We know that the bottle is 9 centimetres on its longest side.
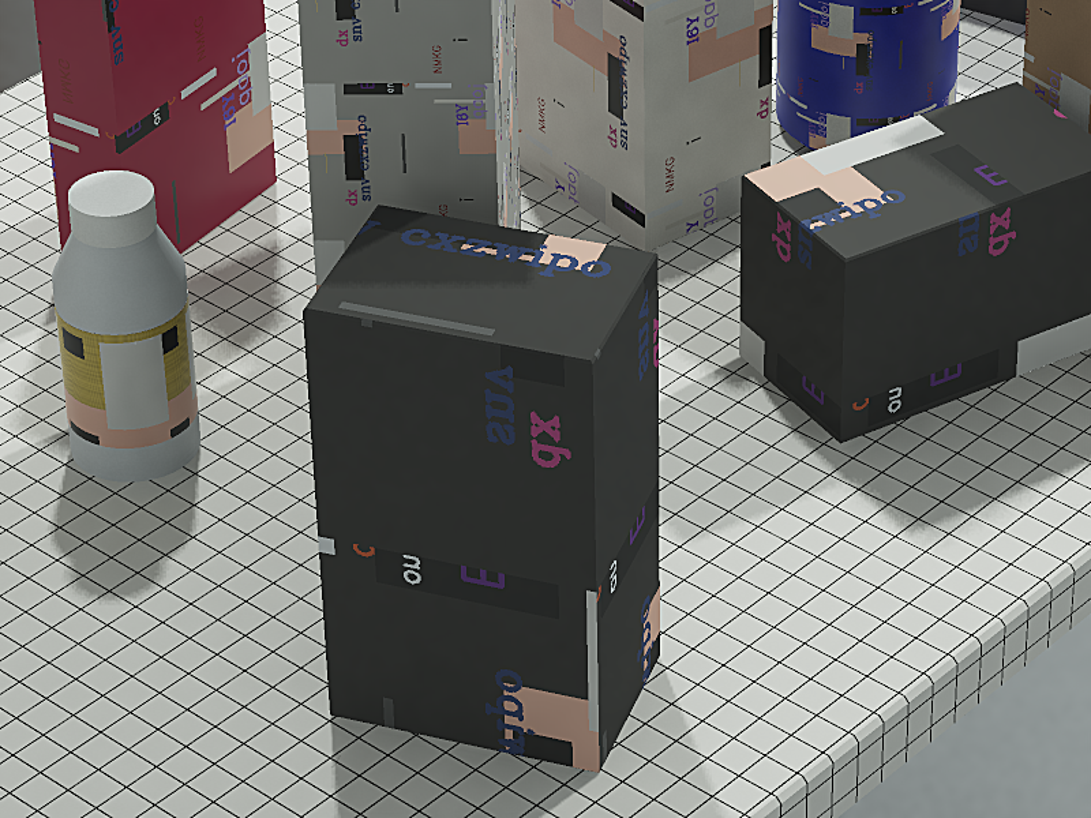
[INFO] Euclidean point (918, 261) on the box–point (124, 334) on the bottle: 22 centimetres
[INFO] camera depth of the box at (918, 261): 110 centimetres
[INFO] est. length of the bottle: 9 centimetres
